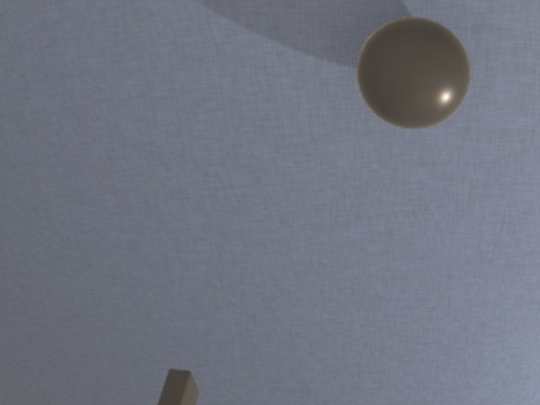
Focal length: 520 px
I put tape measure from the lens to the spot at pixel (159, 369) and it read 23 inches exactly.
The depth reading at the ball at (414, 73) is 10 inches.
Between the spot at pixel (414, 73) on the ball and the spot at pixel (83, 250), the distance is 14 inches.
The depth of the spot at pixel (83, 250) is 19 inches.
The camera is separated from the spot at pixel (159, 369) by 23 inches.
